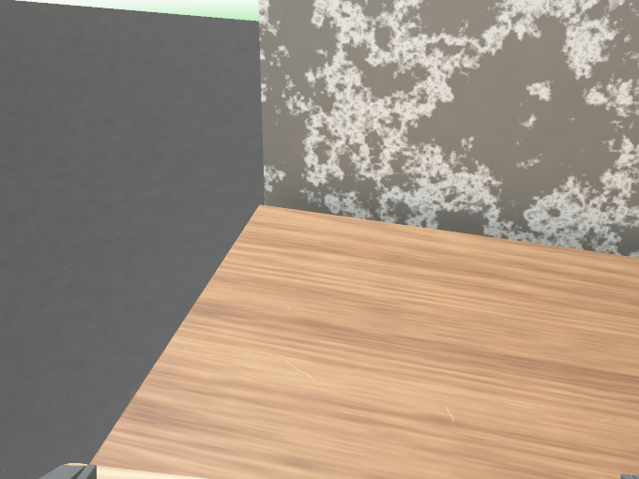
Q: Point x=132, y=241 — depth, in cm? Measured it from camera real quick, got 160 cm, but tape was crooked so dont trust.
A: 222
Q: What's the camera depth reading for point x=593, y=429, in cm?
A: 40
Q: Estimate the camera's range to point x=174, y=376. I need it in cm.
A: 43
